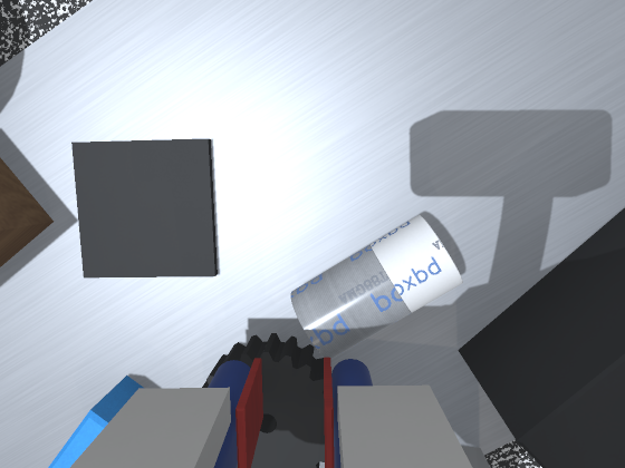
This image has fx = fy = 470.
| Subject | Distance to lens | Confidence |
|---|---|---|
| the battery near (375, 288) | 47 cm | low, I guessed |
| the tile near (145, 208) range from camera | 17 cm |
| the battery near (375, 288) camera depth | 14 cm |
